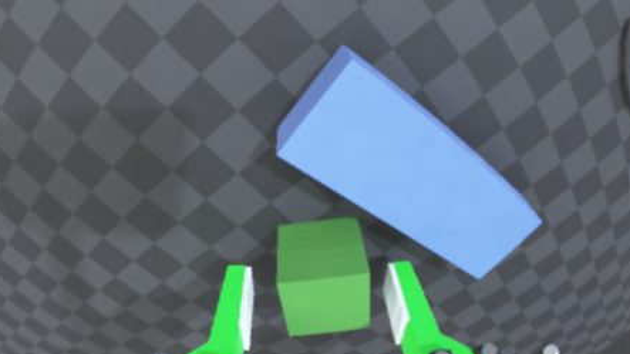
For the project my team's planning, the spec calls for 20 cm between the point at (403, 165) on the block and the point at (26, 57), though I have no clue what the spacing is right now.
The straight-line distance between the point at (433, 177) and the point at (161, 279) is 11.3 cm.
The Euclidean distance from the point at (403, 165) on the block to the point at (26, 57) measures 12.2 cm.
